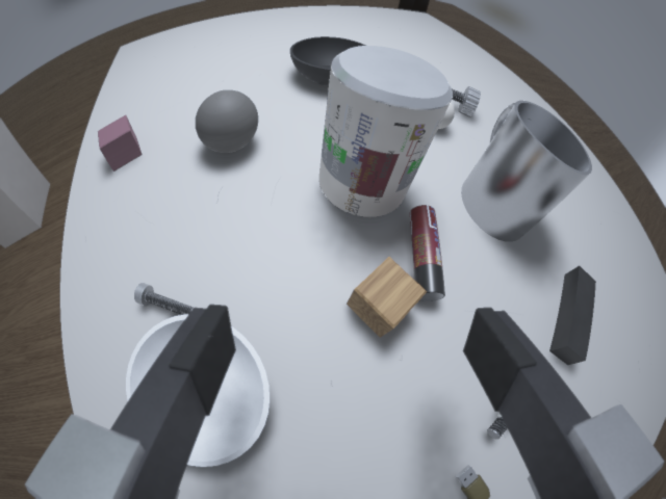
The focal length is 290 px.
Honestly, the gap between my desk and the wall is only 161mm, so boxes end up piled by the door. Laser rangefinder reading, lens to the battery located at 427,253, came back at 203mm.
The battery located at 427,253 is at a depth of 203mm.
